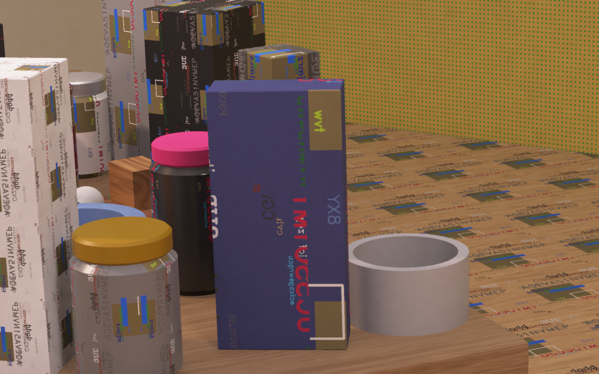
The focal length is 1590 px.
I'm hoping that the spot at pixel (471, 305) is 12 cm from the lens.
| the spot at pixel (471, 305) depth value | 340.8 cm. |
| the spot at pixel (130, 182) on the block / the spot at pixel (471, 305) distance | 205.7 cm. |
